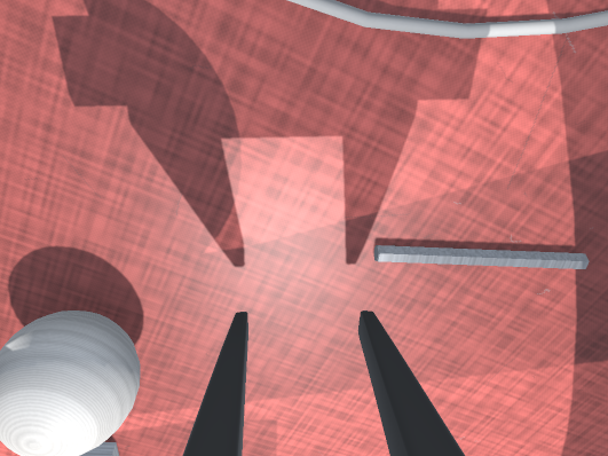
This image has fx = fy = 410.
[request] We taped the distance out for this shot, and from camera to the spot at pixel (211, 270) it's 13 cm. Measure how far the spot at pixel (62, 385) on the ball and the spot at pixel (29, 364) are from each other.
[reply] 1 cm
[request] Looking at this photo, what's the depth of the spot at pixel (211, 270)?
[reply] 13 cm
